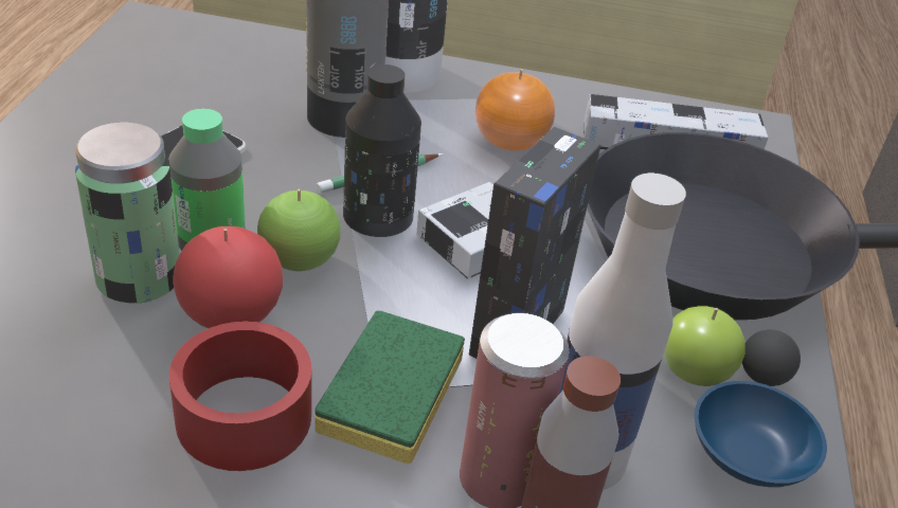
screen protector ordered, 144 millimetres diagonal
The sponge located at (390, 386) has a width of 76 millimetres.
